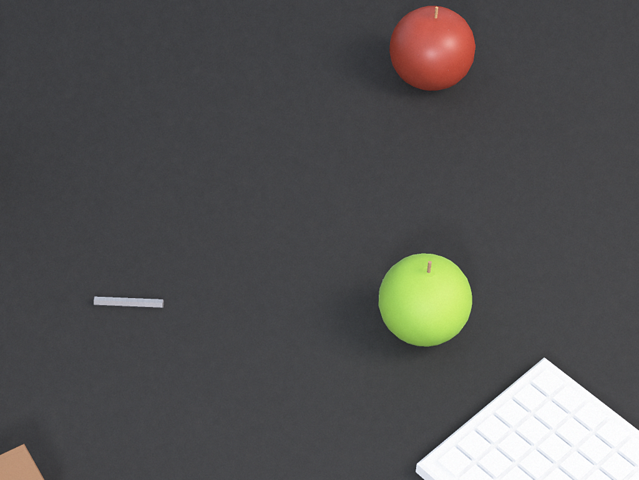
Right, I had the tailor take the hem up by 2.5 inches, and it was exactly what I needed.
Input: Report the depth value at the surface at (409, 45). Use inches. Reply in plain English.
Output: Relative to the camera, the surface at (409, 45) sits at a depth of 44.5 inches.
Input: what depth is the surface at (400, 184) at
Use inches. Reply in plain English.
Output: The camera sees the surface at (400, 184) at a depth of 43.2 inches.
